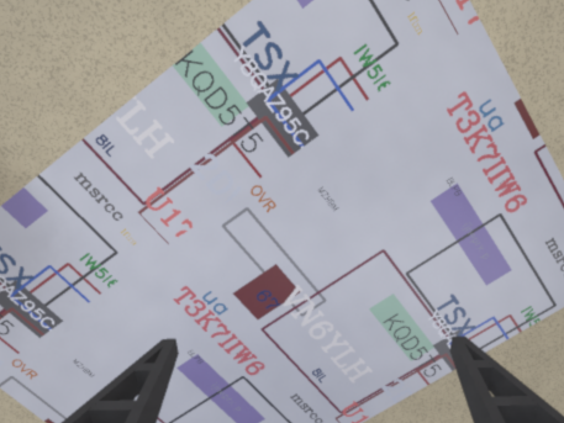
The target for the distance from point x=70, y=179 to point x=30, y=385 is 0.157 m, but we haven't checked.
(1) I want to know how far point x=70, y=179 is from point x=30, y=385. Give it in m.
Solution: 0.122
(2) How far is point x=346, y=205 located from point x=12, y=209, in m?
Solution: 0.151
